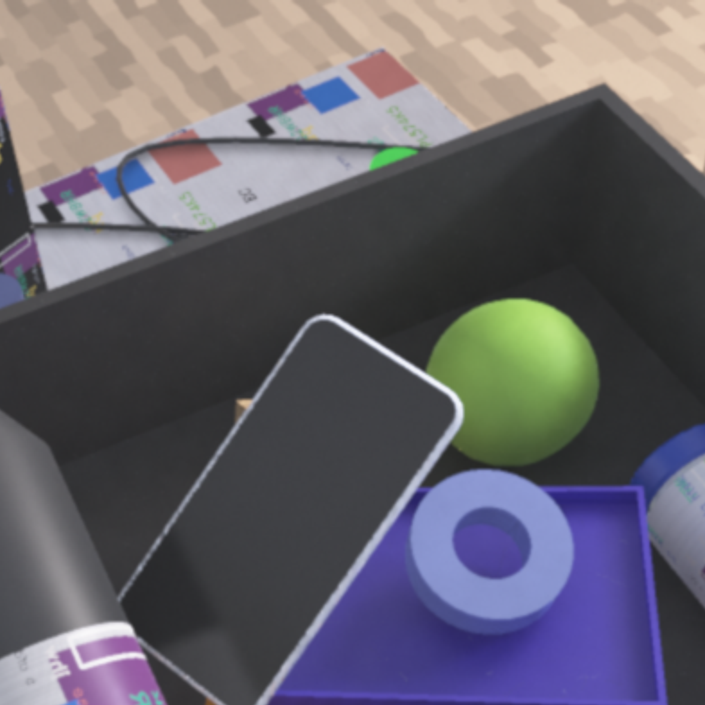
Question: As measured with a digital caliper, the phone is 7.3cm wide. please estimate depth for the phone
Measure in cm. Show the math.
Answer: Actual size: about 7.3 cm (given)
Edge pixels: (211, 463), (361, 567)
Size in the image = sqrt((361 - 211)^2 + (567 - 463)^2) = 183 px
Focal length: about 1410 px
Depth = focal length * actual size / size in the image = 1410 * 7.3 / 183 = 56.2 cm
